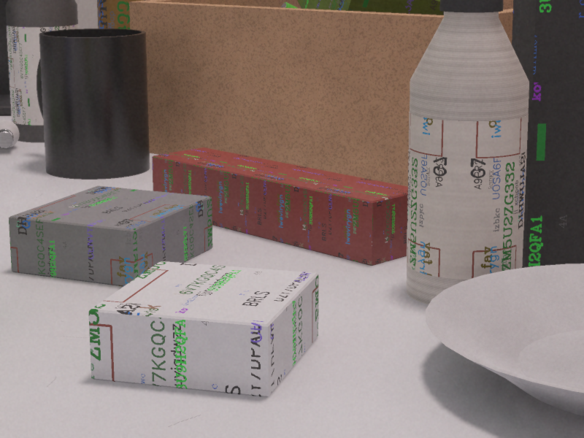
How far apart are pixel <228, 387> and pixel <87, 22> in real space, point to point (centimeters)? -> 464.4 cm
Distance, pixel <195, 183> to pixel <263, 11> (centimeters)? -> 19.4 cm
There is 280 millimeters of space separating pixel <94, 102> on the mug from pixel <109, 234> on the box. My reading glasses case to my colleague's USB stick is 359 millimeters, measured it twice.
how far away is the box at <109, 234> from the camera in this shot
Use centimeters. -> 64.7 cm
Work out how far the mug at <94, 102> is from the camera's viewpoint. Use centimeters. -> 90.7 cm
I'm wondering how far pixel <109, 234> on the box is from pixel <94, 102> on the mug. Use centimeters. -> 28 cm
